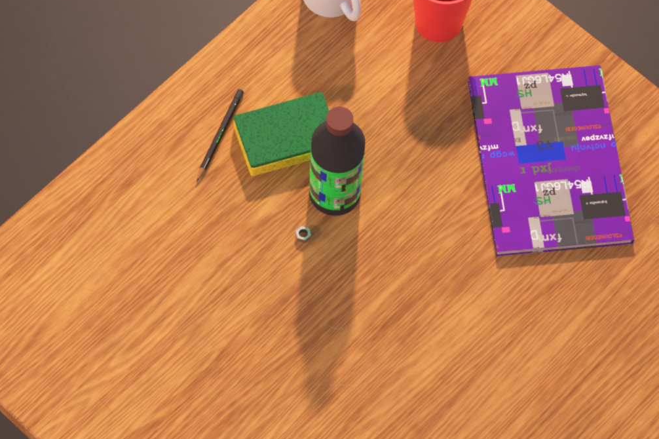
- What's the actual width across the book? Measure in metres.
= 0.16
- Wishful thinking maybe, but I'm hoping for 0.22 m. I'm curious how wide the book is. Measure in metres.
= 0.16
